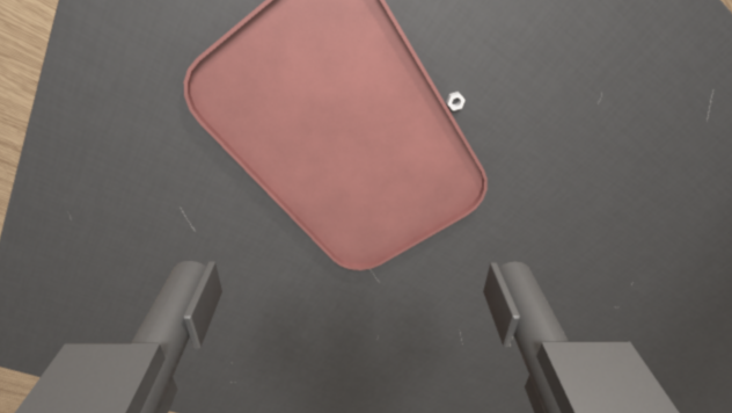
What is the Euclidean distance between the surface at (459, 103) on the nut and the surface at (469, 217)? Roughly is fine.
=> 0.13 m
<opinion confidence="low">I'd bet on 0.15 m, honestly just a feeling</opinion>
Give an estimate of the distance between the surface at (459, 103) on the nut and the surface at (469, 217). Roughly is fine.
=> 0.13 m
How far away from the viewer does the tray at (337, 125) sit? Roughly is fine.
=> 0.36 m
